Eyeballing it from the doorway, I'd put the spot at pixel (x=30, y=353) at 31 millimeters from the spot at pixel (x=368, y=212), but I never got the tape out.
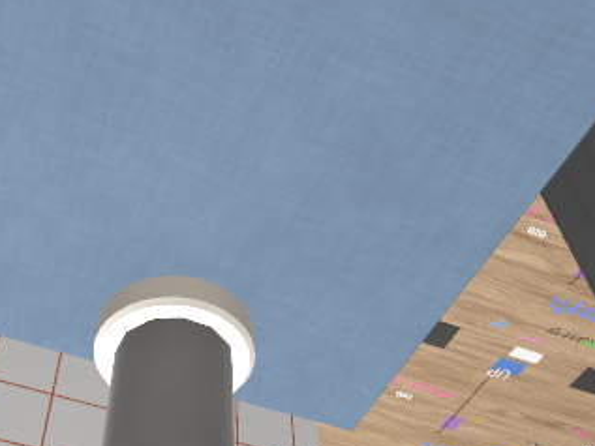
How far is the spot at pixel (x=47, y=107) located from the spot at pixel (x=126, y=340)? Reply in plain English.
The straight-line distance between the spot at pixel (x=47, y=107) and the spot at pixel (x=126, y=340) is 132 millimeters.

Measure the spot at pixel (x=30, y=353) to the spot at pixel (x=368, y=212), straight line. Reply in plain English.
The Euclidean distance from the spot at pixel (x=30, y=353) to the spot at pixel (x=368, y=212) measures 260 millimeters.

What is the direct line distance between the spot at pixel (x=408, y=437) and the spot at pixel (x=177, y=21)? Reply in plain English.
The segment joining the spot at pixel (x=408, y=437) and the spot at pixel (x=177, y=21) has a length of 1315 millimeters.

